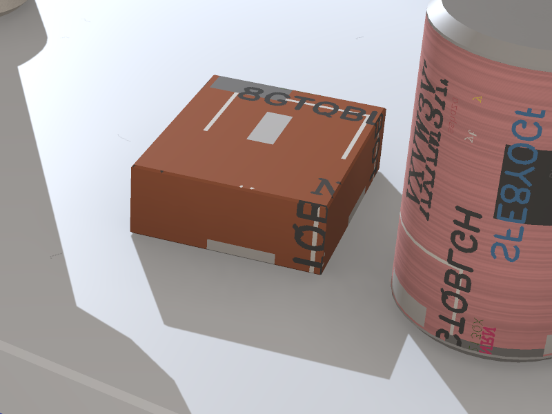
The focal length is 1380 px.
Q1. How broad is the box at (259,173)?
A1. roughly 9 cm

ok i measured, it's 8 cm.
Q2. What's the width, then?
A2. It's 8 cm, as stated.

